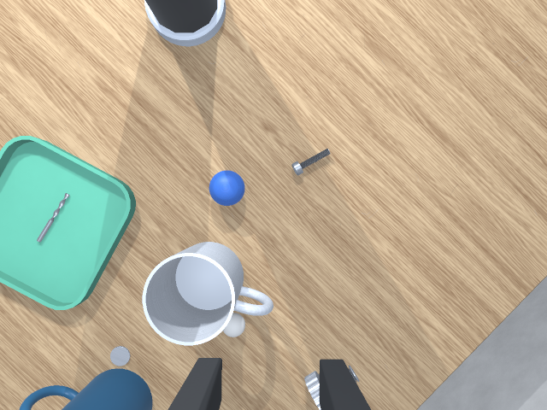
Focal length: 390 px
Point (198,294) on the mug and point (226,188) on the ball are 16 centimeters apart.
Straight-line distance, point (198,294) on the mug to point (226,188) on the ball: 16 centimeters.
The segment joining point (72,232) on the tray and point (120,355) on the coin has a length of 19 centimeters.
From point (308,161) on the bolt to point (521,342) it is 77 centimeters.
